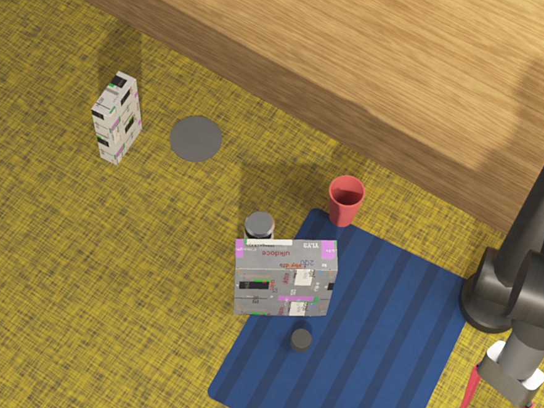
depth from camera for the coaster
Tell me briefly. About 2 metres.
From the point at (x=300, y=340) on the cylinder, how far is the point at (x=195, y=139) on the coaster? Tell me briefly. Roughly 0.47 metres in a straight line.
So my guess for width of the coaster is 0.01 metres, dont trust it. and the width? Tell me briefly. 0.1 metres or so.
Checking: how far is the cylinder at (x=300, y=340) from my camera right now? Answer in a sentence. That's 1.8 metres.
